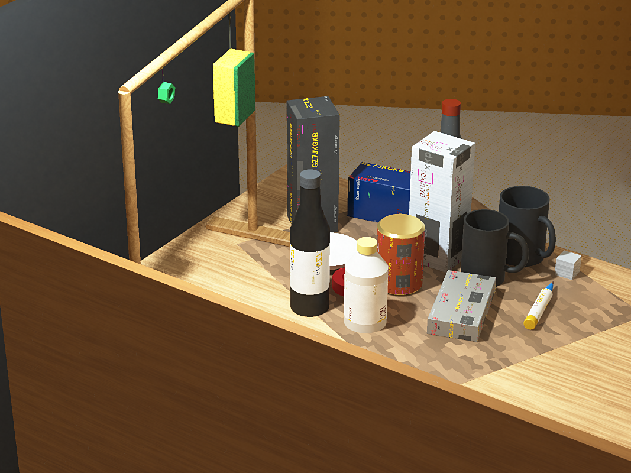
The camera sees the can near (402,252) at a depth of 2.38 m.
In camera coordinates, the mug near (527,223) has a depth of 2.47 m.
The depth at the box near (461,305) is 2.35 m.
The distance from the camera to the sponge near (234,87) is 2.31 m.
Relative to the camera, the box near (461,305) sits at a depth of 2.35 m.
